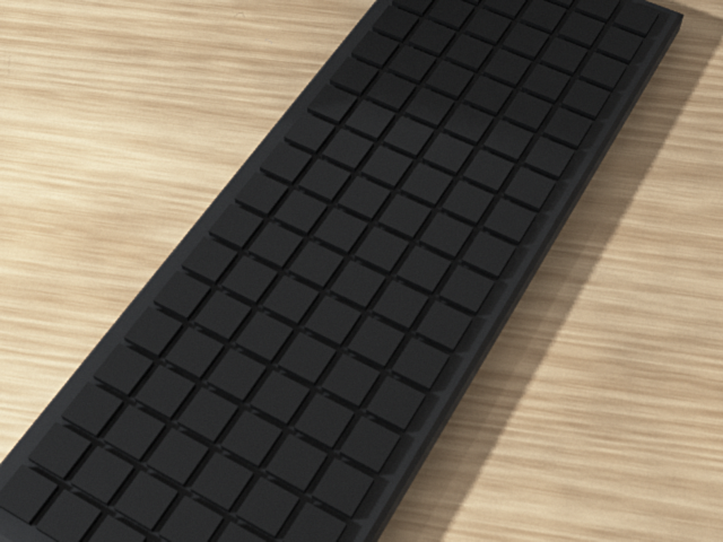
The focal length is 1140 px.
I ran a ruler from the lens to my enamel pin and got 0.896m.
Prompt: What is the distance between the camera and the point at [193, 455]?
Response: Around 0.406m

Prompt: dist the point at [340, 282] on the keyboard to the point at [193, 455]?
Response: Around 0.089m

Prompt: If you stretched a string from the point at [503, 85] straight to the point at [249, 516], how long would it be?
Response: Around 0.223m

